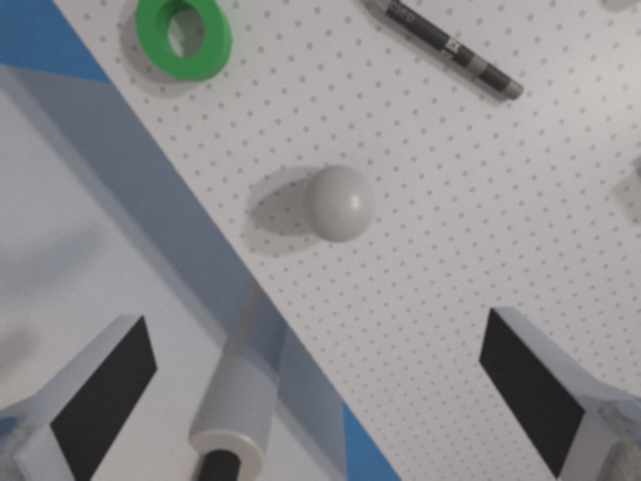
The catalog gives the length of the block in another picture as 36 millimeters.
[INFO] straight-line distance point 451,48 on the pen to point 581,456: 232 millimeters
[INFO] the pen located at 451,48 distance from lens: 216 millimeters
